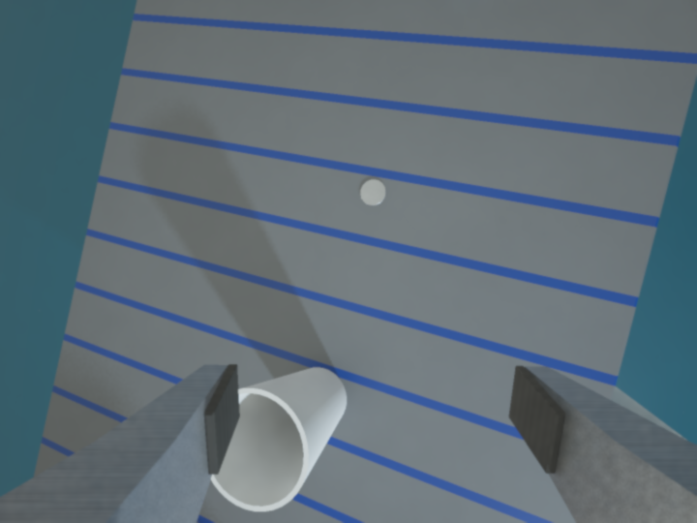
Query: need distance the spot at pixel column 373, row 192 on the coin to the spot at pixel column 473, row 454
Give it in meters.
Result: Around 0.225 m.
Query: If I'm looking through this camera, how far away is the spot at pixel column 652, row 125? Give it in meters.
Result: It's roughly 0.29 m from the lens.
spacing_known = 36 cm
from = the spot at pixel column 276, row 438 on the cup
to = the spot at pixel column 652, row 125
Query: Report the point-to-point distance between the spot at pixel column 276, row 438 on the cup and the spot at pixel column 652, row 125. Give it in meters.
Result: It comes to 0.36 m.
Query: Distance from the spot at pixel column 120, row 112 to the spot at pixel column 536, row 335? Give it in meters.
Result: 0.455 m
